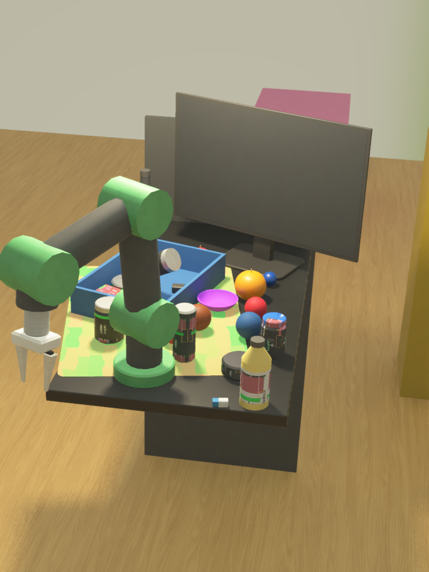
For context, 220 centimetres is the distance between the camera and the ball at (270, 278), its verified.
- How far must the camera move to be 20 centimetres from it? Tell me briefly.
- That comes to 200 centimetres.
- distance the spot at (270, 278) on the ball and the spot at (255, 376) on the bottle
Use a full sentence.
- The direct distance between the spot at (270, 278) on the ball and the spot at (255, 376) on the bottle works out to 53 centimetres.
